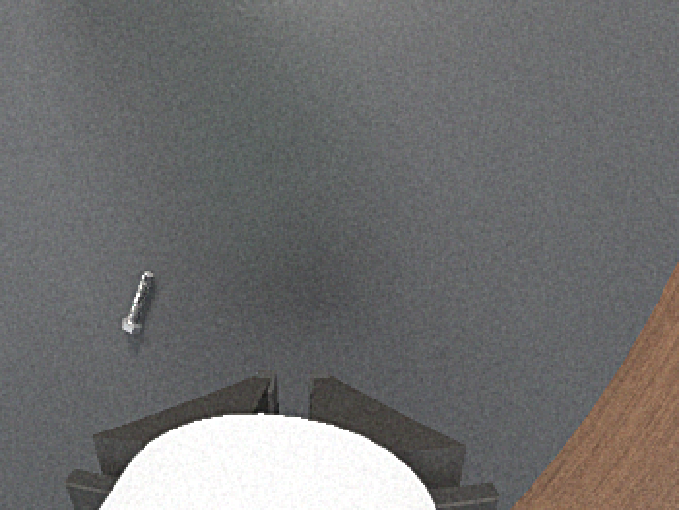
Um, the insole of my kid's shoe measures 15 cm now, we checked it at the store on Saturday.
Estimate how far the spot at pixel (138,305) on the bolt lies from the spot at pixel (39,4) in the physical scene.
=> 15.6 cm
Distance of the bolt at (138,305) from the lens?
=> 17.1 cm
